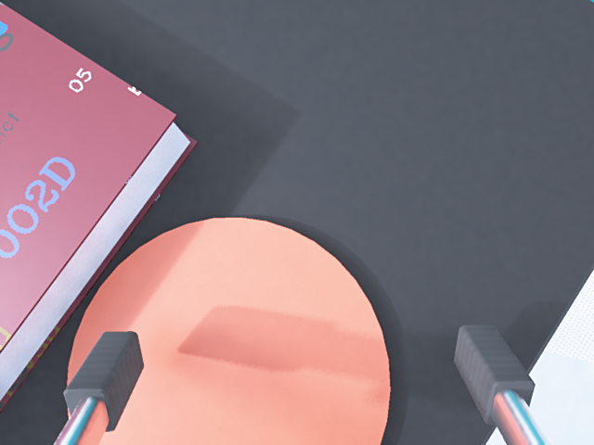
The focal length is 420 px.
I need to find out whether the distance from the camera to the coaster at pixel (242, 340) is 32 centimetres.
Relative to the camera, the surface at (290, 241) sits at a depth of 12.9 centimetres.
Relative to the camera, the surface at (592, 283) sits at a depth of 92.9 centimetres.
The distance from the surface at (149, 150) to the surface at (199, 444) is 8.6 centimetres.
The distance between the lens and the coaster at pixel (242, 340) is 12.4 centimetres.
